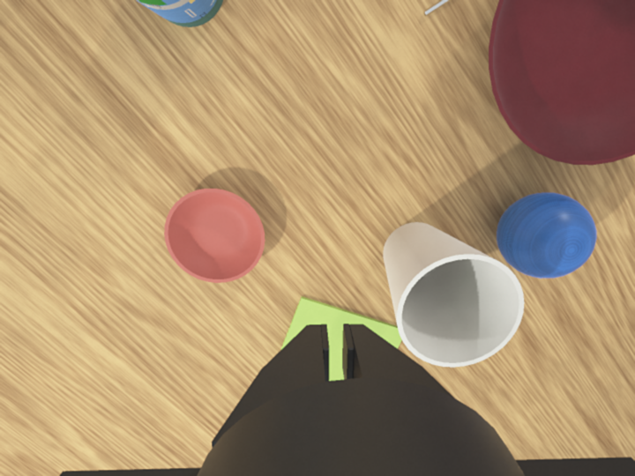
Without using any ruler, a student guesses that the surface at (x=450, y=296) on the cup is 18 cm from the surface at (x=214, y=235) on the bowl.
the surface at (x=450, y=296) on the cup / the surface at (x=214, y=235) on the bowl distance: 20 cm
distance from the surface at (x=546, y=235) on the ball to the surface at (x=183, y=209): 27 cm
